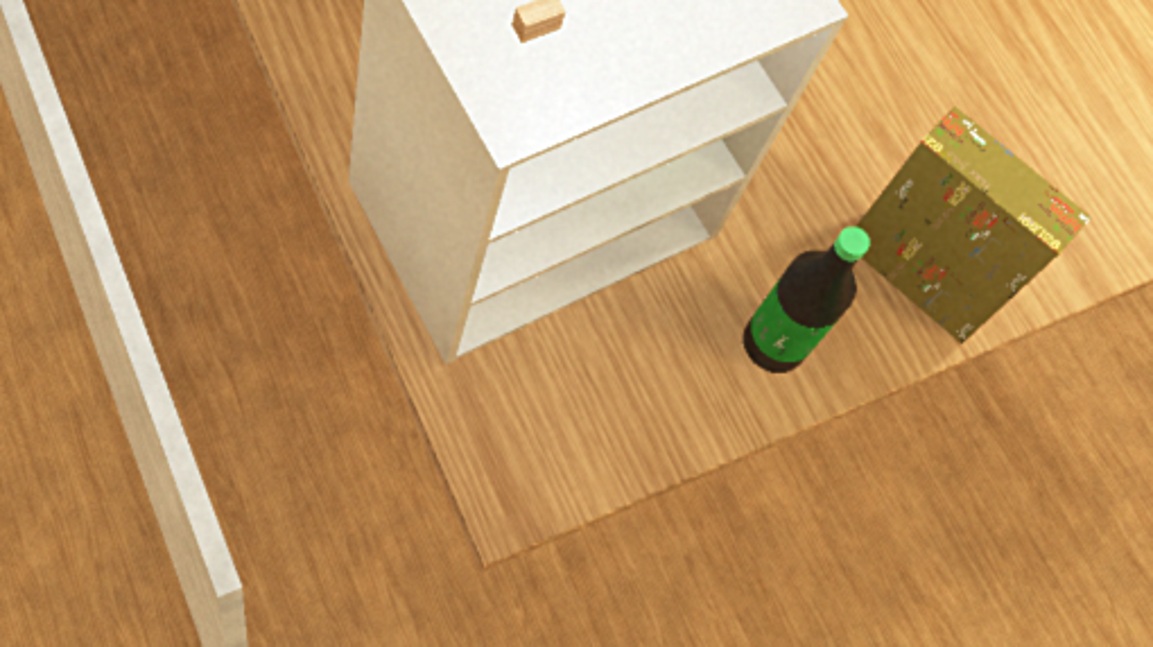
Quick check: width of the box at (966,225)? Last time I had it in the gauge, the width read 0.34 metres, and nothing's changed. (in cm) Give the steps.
Real span = 34.0 cm (as stated)
No estimate is needed, so the answer is 34.0 cm.
